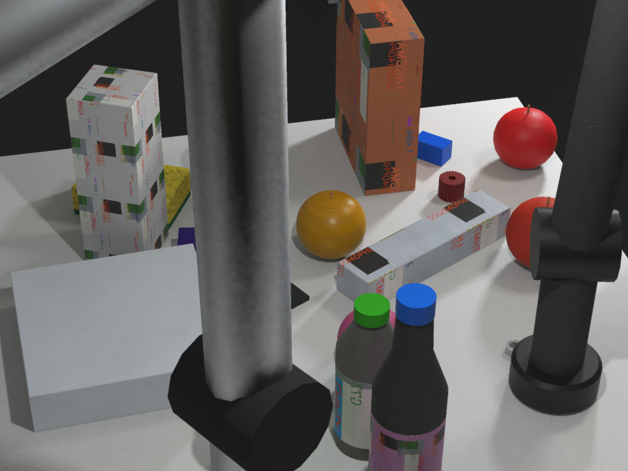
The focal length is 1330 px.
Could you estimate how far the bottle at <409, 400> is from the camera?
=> Roughly 1020mm.
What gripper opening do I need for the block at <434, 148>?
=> Roughly 40mm.
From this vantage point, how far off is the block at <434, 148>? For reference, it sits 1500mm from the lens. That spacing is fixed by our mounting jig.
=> 1500mm.
